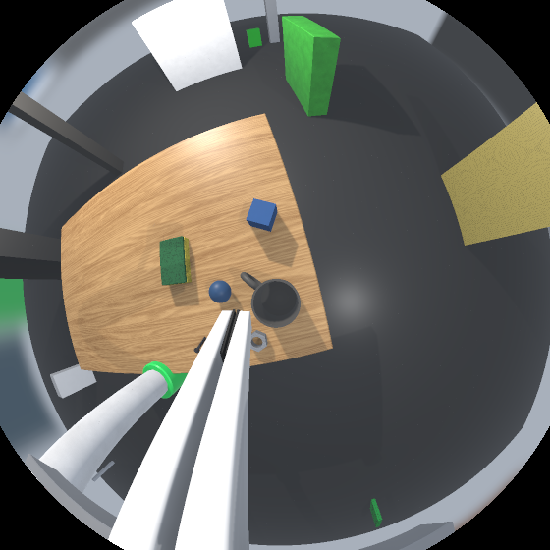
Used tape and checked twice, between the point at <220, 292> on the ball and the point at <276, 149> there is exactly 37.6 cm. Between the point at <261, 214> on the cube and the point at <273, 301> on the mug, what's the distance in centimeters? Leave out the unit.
18.2

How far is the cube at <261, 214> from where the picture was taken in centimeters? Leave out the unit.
37.8

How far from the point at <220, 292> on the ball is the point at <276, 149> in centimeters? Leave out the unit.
37.6

